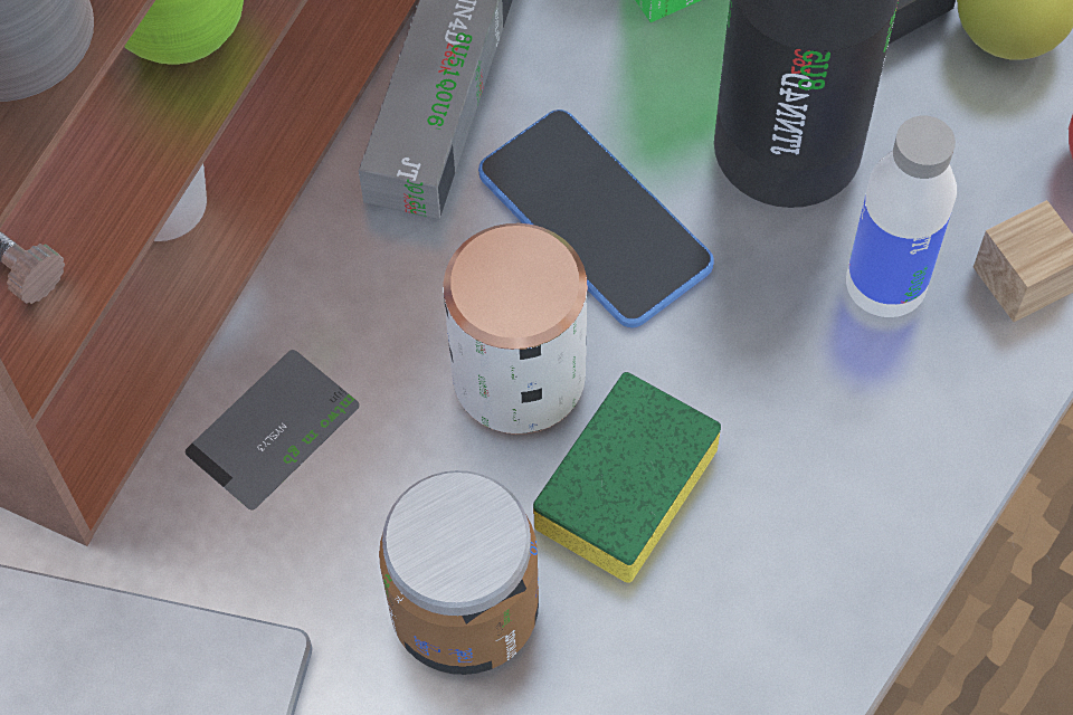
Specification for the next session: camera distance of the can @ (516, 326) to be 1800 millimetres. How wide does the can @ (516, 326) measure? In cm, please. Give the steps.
Distance: about 108.8 cm
Edges: (447, 329), (586, 329)
Apparent span = 586 - 447 = 139 px
Focal length: about 2110 px
True span = distance * apparent span / focal length = 108.8 * 139 / 2110 = 7.2 cm
